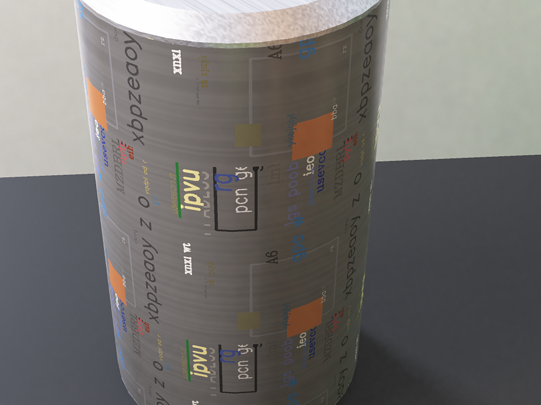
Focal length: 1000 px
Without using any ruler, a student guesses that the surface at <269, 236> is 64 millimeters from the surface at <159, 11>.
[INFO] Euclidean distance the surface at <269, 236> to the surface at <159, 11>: 54 millimeters
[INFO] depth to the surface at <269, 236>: 212 millimeters
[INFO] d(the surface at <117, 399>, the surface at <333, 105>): 114 millimeters
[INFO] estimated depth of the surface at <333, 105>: 199 millimeters
